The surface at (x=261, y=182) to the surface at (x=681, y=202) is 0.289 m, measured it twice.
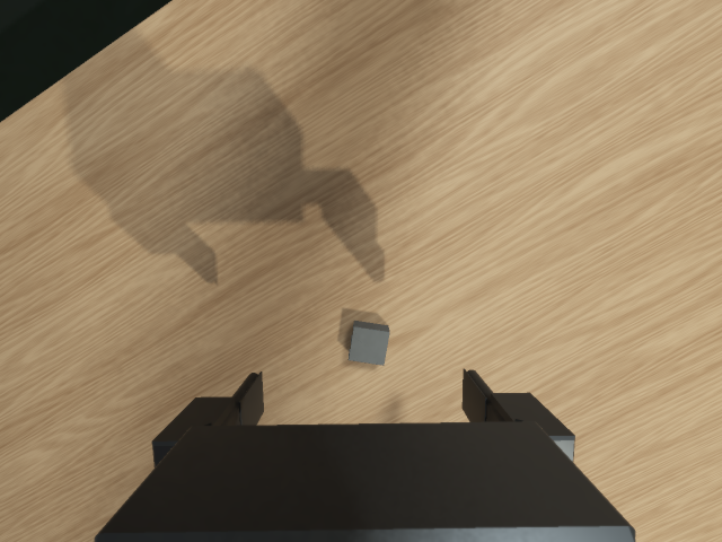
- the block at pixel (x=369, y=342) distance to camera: 0.225 m
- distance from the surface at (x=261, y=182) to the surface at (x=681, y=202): 0.289 m
